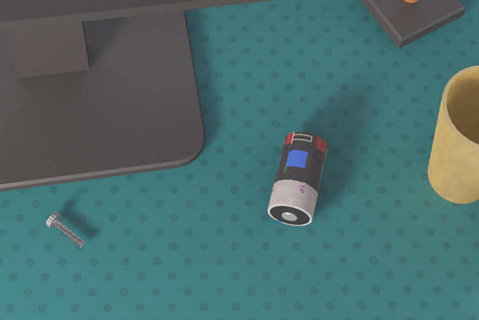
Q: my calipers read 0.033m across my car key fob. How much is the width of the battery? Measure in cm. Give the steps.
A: Depth ≈ 76.4 cm
Opposite edges: (277, 173), (319, 183)
Span in pixels = sqrt((319 - 277)^2 + (183 - 173)^2) = 43 px
Focal length ≈ 1050 px
Physical span = depth * span in pixels / focal length = 76.4 * 43 / 1050 = 3.1 cm
